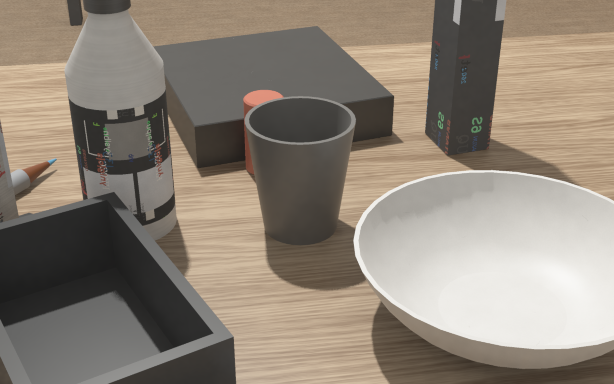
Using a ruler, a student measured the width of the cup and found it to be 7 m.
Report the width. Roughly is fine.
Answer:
I think there's been a mix-up: it looks like 7cm, not 7 m.
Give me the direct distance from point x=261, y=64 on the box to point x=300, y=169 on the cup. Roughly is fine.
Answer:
25cm
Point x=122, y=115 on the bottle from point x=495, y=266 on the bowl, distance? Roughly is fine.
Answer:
27cm
